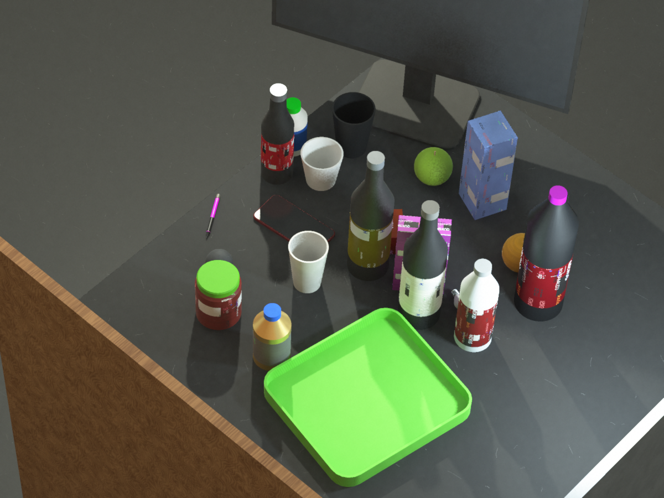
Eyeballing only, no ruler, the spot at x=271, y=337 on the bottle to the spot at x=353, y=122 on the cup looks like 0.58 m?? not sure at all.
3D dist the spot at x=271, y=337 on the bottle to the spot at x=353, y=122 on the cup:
0.56 m
